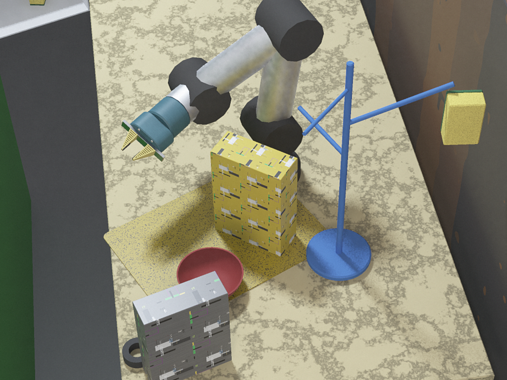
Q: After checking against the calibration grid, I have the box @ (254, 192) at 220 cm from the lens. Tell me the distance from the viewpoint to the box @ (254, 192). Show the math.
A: Distance ~ 220.0 cm (from the question)
No estimate is needed, so the answer is 220.0 cm.
